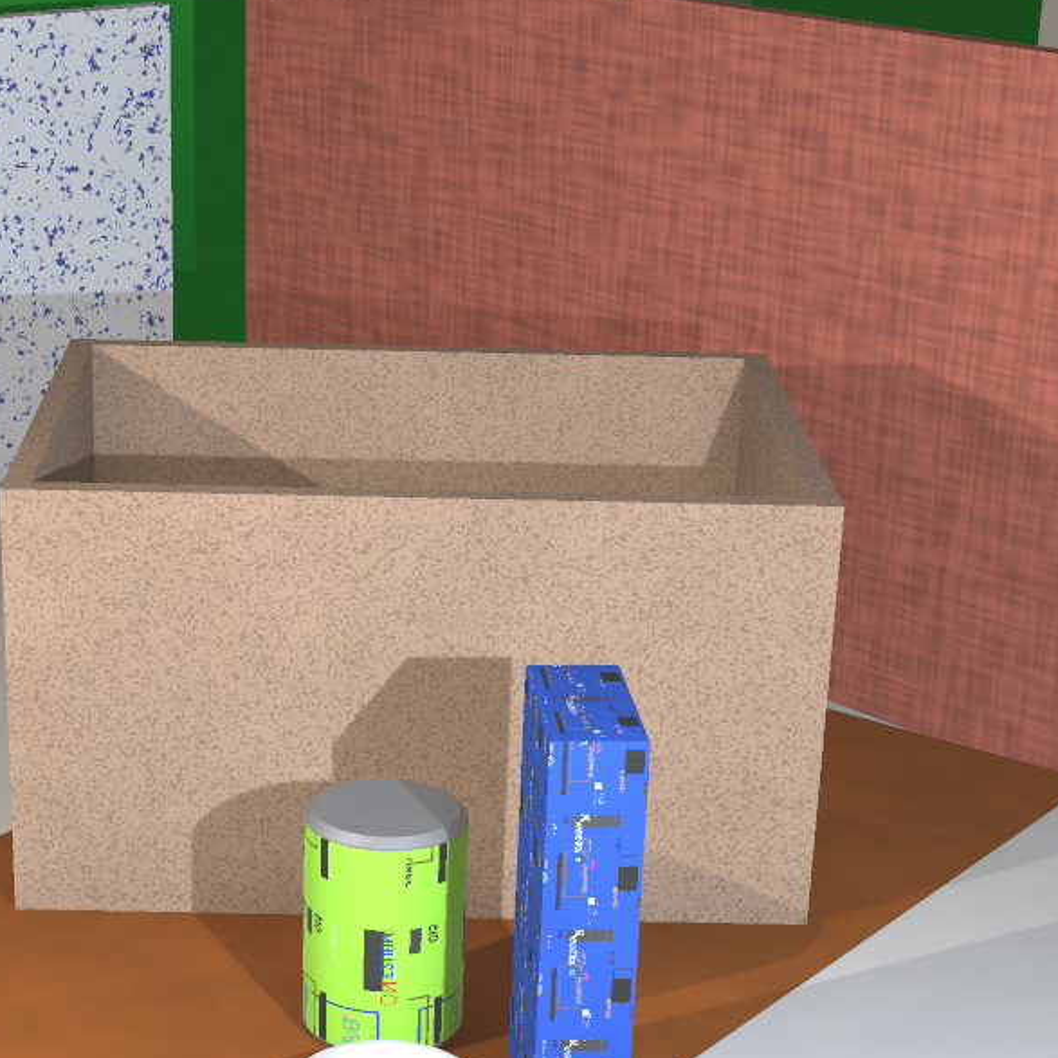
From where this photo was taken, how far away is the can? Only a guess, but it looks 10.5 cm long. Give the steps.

True span ≈ 11.8 cm
Edges: (382, 1038), (387, 778)
Span in pixels = √((387 - 382)² + (1038 - 778)²) = 260 px
Focal length ≈ 2680 px
Distance = focal length · true span / span in pixels = 2680 · 11.8 / 260 = 121.6 cm
